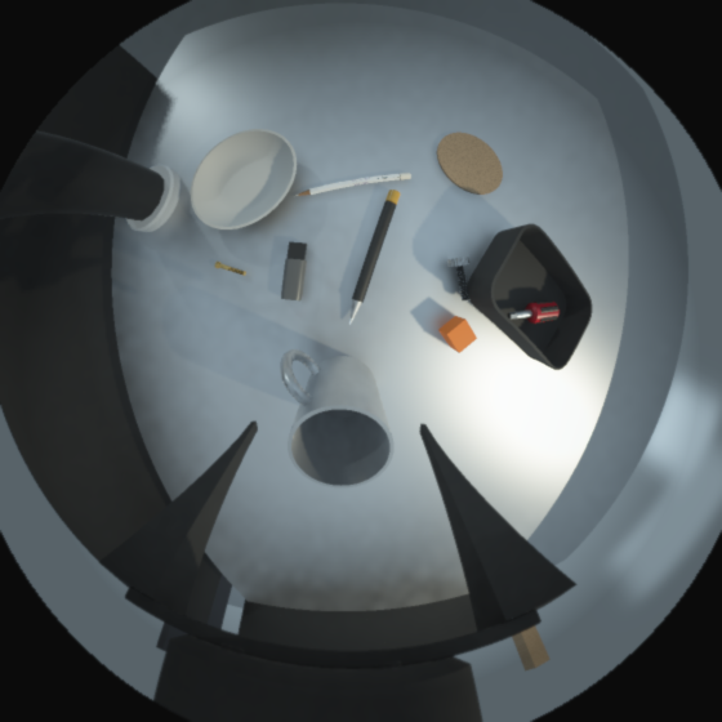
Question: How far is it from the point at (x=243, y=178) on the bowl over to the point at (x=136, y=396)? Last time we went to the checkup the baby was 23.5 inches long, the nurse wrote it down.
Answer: approx. 13.4 inches

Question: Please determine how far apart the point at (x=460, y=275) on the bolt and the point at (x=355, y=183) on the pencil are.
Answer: approx. 5.7 inches

